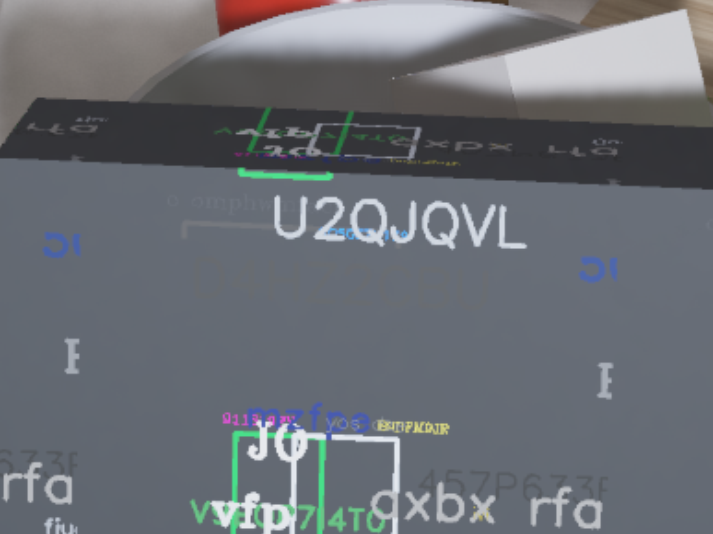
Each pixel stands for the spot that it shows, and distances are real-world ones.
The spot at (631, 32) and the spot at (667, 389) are 15.5 centimeters apart.
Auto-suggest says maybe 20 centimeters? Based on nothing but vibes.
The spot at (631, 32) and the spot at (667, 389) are 15.5 centimeters apart.
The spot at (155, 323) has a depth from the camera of 88.7 centimeters.
